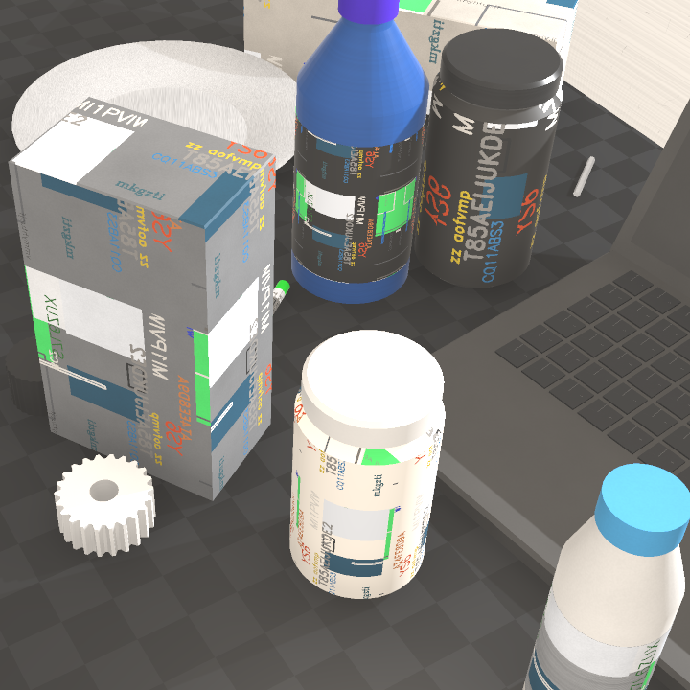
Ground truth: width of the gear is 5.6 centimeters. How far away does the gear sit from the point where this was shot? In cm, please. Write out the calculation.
True size = 5.6 cm (your figure)
Edges: (56, 509), (154, 501)
Size in pixels = √((154 − 56)² + (509 − 501)²) = 98 px
Focal length ≈ 1220 px
Distance = focal length × true size ÷ size in pixels = 1220 × 5.6 ÷ 98 = 69.7 cm
